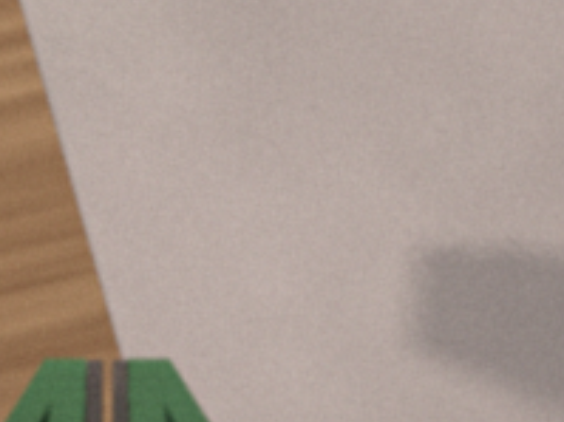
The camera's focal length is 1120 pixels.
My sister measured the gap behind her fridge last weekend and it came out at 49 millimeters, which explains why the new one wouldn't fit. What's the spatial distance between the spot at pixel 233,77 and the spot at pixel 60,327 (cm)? Around 4.1 centimetres.
